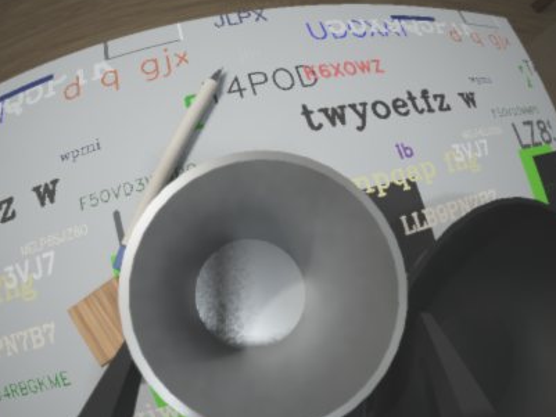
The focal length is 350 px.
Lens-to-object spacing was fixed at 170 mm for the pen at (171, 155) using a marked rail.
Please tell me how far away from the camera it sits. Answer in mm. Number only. 170
